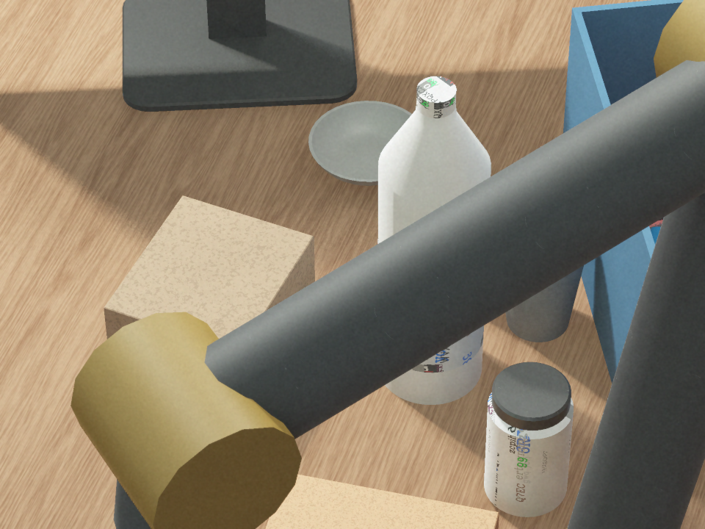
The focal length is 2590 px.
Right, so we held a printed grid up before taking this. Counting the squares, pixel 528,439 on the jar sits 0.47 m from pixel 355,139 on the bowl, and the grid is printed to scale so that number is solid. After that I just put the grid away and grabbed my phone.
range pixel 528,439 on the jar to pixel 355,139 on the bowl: 0.47 m.
